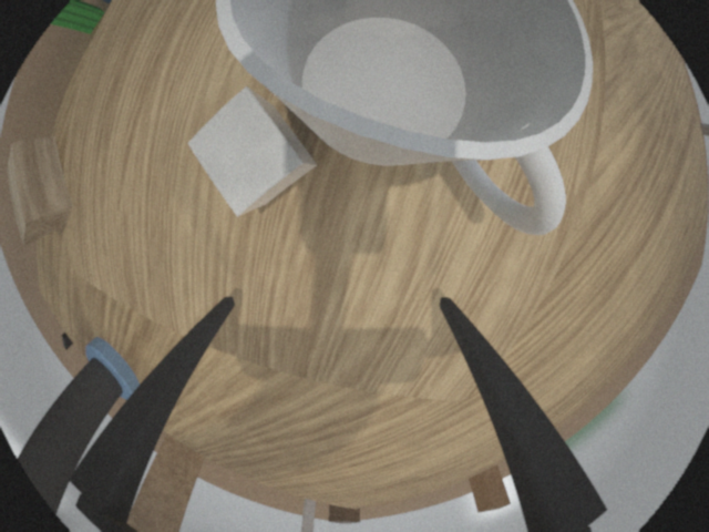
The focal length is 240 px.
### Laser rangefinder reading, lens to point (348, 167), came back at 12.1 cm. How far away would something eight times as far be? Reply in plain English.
That would be 96.8 cm.

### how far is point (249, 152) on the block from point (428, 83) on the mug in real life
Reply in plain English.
9.7 cm

